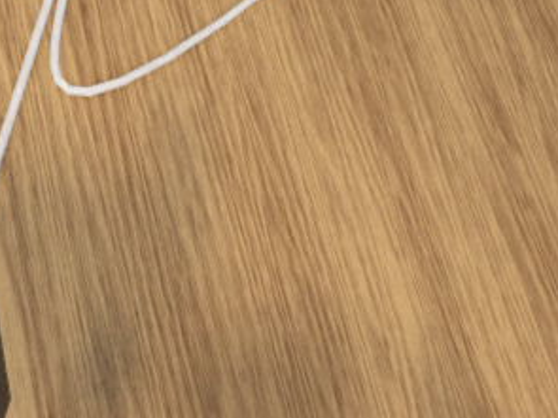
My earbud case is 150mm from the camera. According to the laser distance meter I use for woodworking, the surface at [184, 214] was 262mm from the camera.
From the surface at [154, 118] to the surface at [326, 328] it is 86mm.
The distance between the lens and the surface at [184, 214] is 262mm.
